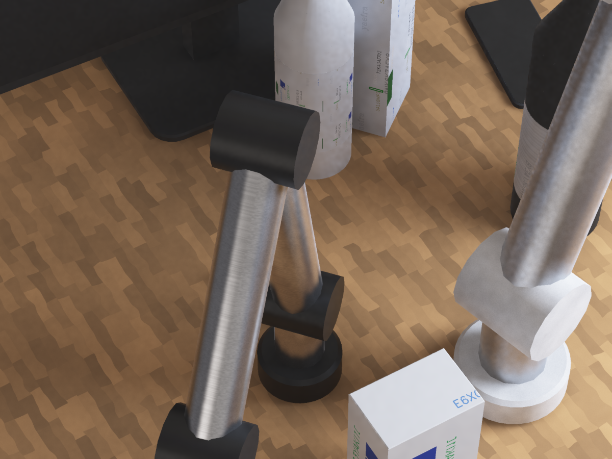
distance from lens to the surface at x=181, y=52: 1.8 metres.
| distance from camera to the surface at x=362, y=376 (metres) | 1.5 |
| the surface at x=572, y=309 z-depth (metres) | 1.4 |
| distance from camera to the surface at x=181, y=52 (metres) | 1.8 |
